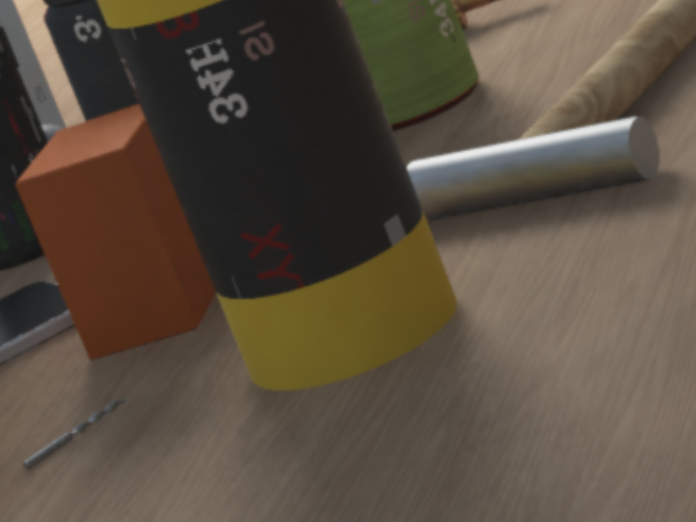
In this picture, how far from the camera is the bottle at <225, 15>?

About 96 cm.

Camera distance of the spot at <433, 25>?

About 130.4 cm.

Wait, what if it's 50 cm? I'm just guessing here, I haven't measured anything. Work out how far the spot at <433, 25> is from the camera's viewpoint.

About 130.4 cm.

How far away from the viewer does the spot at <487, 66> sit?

About 136.9 cm.

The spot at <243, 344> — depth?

About 102.4 cm.

